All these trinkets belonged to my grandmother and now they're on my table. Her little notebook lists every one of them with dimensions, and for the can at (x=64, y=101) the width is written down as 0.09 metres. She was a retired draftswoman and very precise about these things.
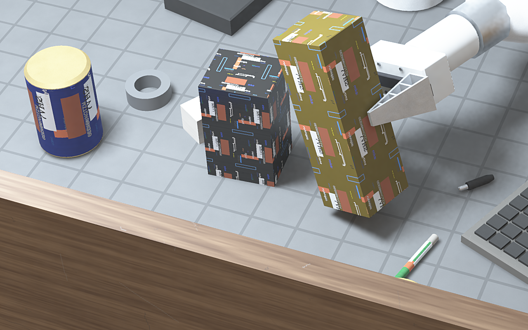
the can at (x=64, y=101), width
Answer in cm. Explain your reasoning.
True size = 9.0 cm (given)
Answer: 9.0 cm
